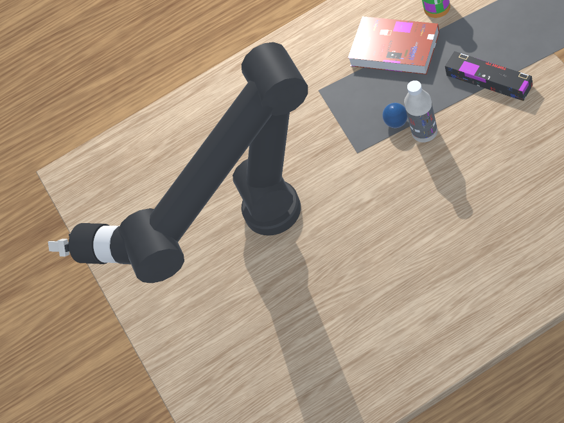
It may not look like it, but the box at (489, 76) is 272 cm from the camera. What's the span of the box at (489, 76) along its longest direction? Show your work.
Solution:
Depth = 272.0 cm (as stated)
Endpoints: (447, 62), (530, 89)
Apparent span = sqrt((530 - 447)**2 + (89 - 62)**2) = 87 px
Focal length ~ 1220 px
Physical span = depth * apparent span / focal length = 272.0 * 87 / 1220 = 19.4 cm
